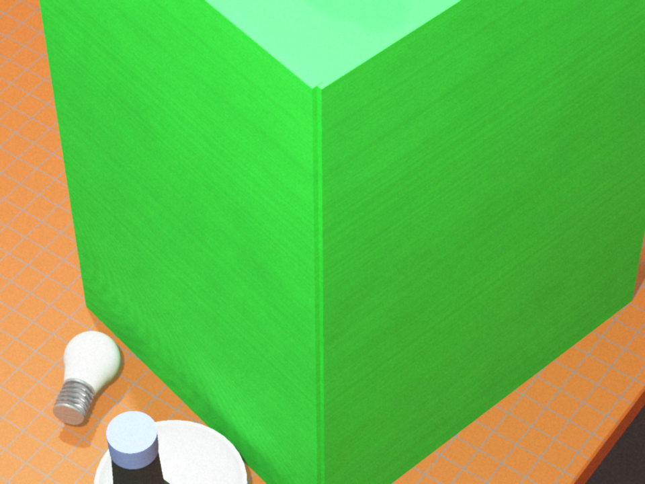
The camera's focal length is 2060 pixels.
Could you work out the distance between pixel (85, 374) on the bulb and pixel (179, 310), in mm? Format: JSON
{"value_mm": 116}

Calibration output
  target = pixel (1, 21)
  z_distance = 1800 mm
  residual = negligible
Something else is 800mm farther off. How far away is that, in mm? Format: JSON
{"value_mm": 2600}

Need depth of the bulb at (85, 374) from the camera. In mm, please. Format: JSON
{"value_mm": 1517}

